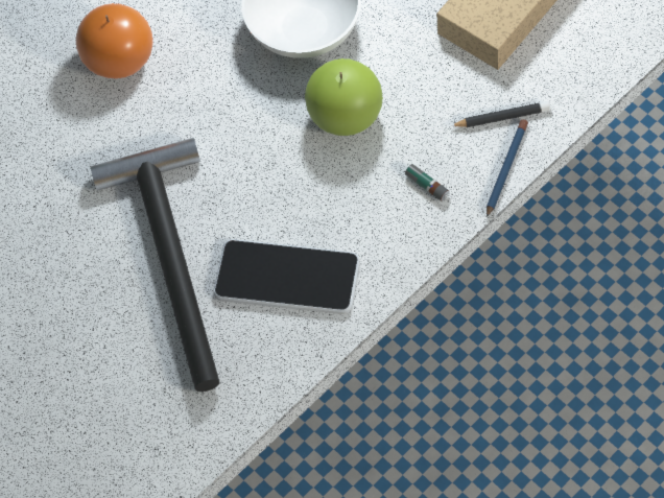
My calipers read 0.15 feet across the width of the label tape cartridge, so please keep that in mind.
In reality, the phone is 0.2 feet wide.
